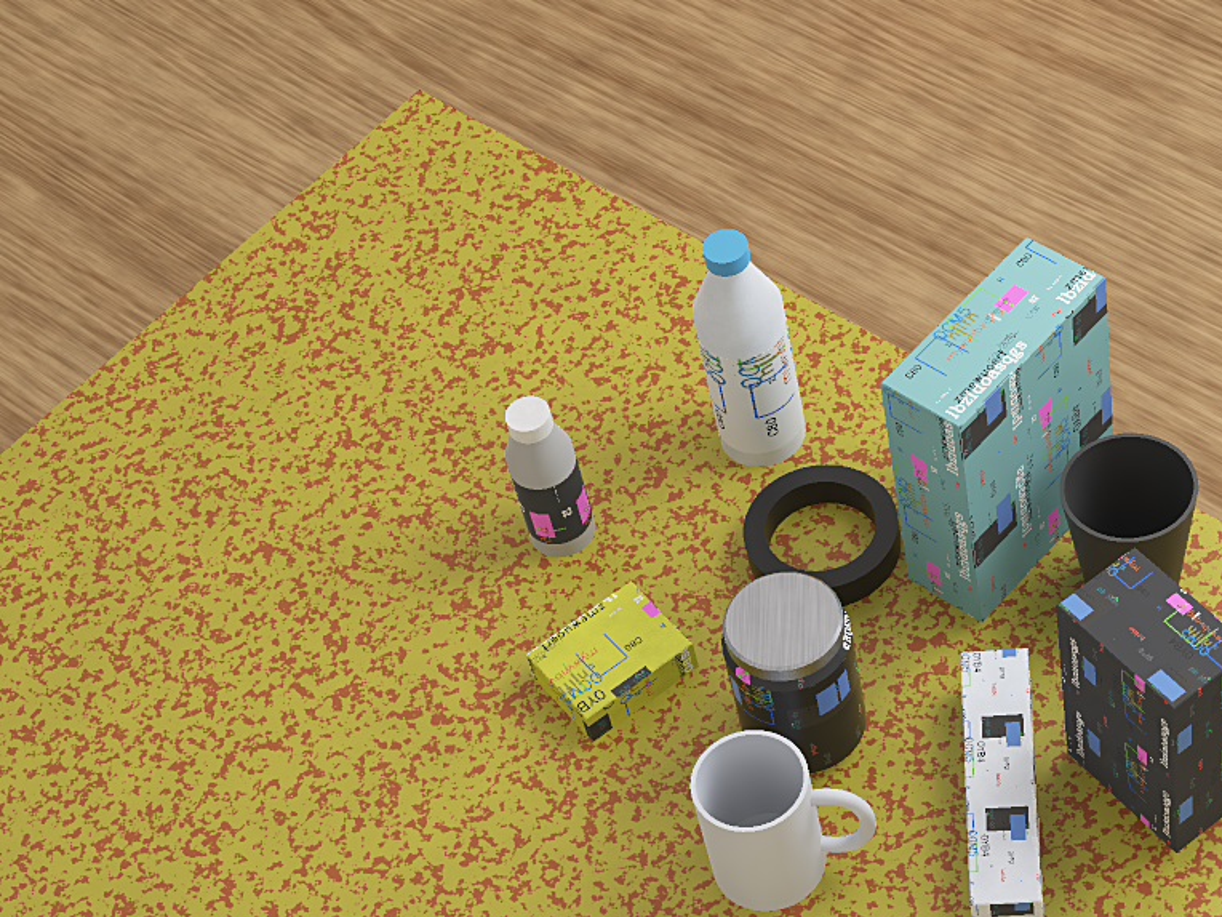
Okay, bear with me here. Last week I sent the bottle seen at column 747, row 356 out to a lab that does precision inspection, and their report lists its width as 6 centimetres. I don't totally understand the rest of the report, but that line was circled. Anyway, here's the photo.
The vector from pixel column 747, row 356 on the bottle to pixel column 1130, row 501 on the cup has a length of 28 centimetres.
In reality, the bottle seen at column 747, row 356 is 6 centimetres wide.
